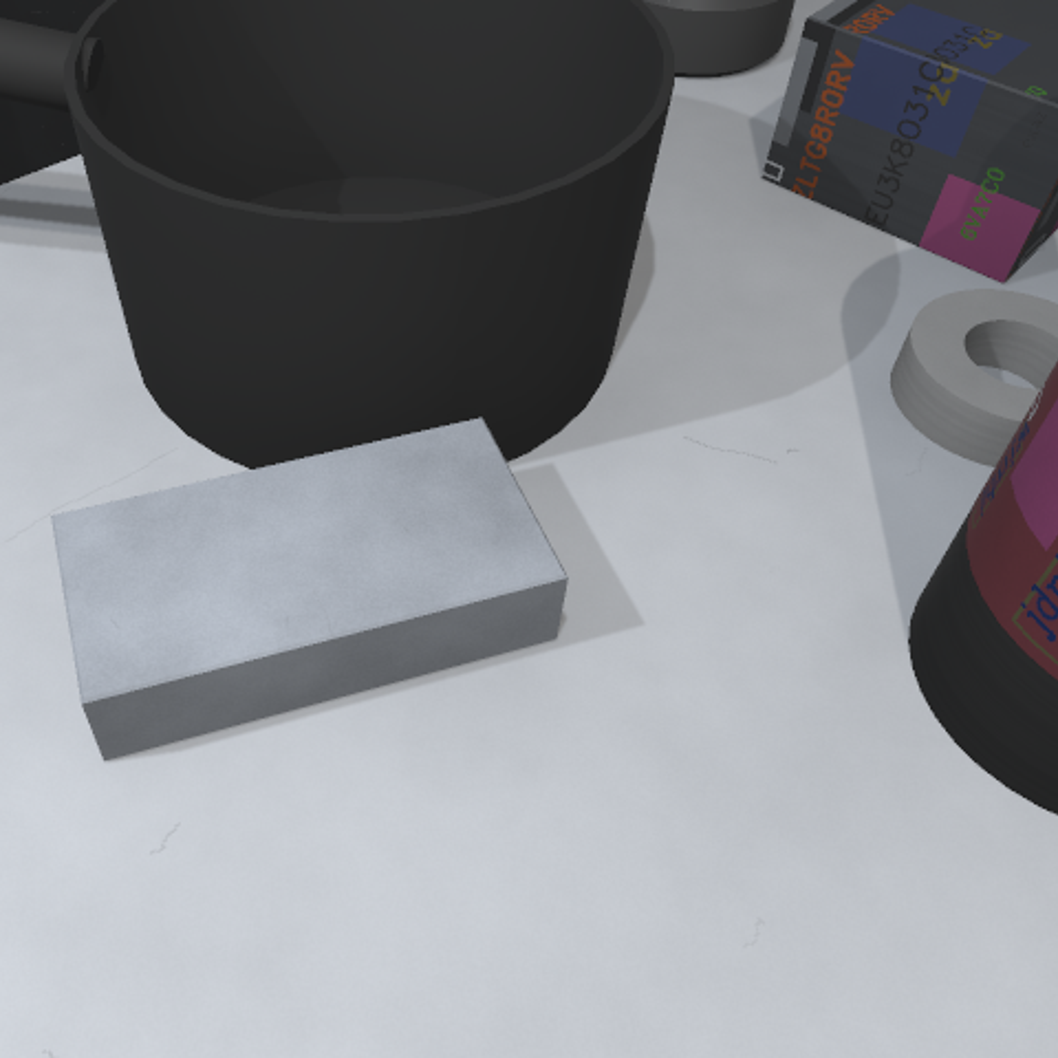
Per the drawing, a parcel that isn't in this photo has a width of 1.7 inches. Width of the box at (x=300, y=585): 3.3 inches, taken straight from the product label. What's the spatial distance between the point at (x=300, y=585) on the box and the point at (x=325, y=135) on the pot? 11 inches
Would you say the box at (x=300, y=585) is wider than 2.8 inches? Yes
